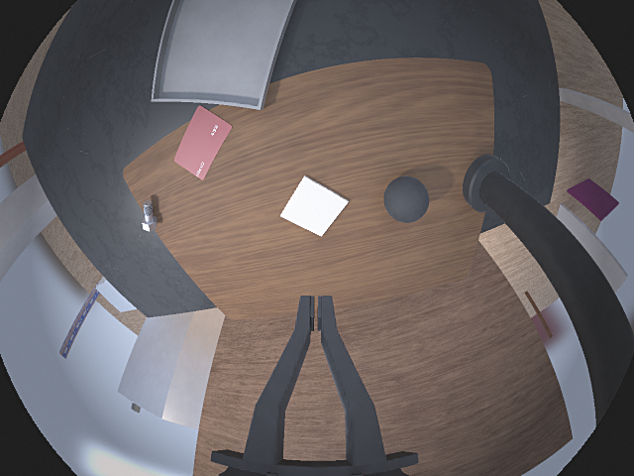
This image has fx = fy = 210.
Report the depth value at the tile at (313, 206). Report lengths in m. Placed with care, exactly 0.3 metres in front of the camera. 0.3 metres
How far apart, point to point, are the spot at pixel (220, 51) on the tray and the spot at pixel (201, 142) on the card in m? roughly 0.128 metres
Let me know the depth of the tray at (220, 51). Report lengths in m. roughly 0.163 metres
